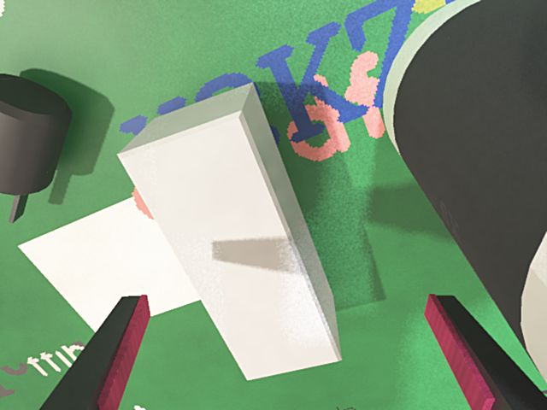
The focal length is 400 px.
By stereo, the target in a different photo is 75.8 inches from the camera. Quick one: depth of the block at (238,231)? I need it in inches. 4.4 inches.
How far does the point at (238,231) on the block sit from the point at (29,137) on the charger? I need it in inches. 2.6 inches.
